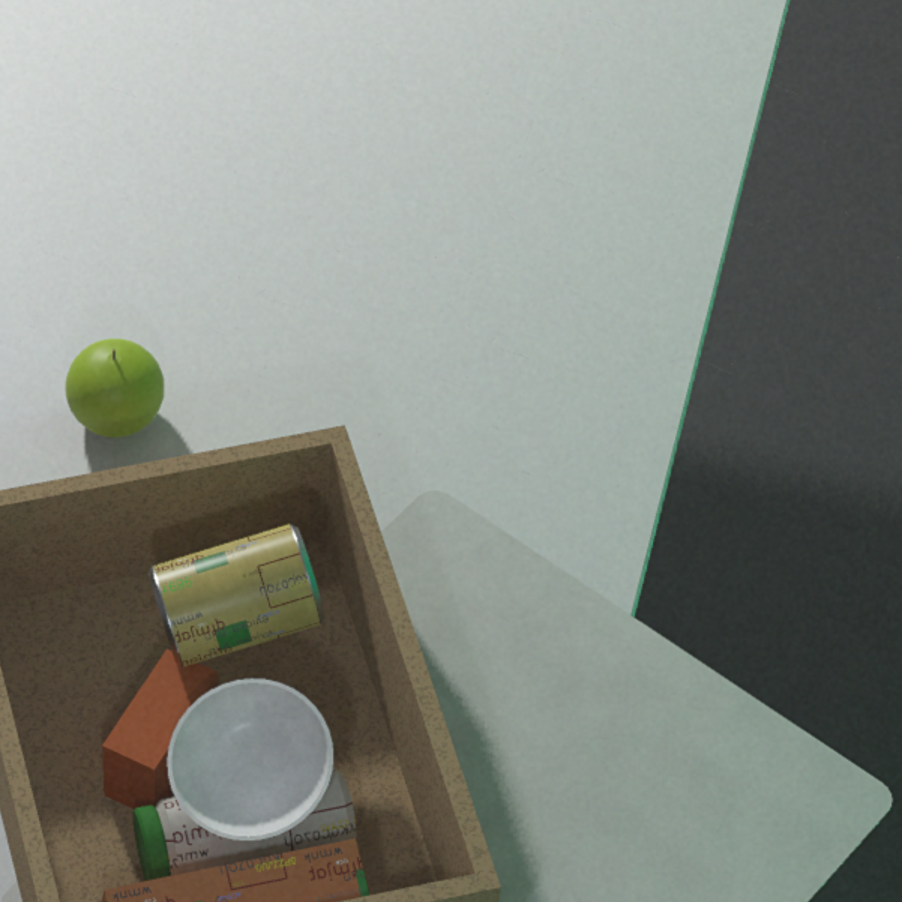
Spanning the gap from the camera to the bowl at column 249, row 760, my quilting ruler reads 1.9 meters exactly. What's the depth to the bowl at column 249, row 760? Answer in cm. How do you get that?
Distance from the camera = 190.0 cm (given)
No estimate is needed, so the answer is 190.0 cm.
